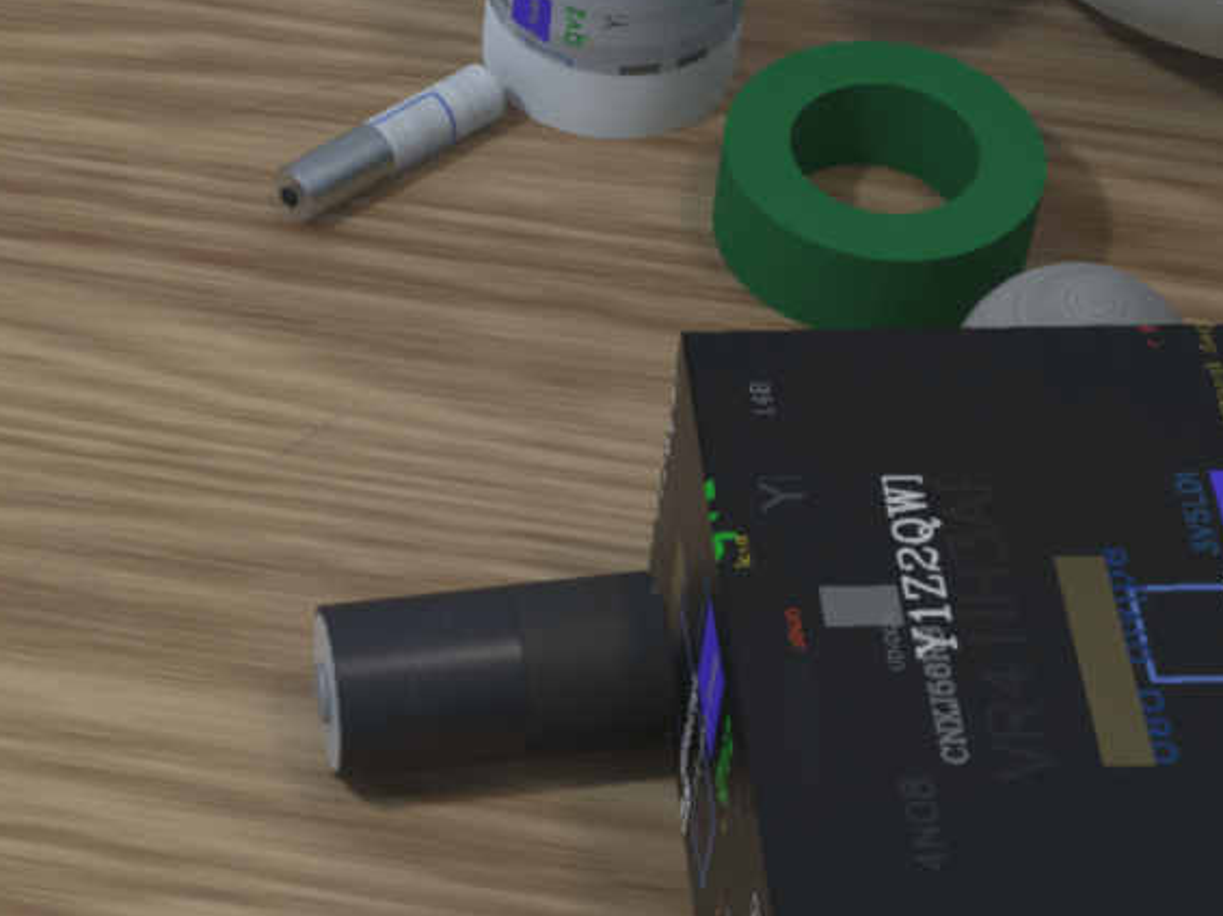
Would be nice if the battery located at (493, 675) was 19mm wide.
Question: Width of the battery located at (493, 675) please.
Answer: approx. 25mm

